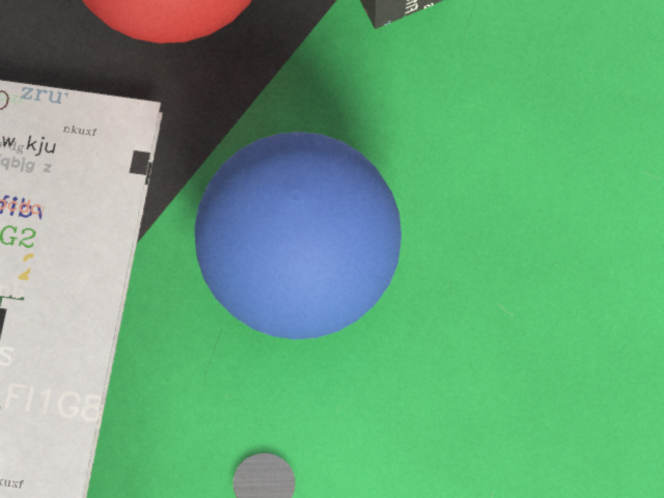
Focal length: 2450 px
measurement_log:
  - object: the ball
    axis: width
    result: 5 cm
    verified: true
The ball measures 5 cm across.
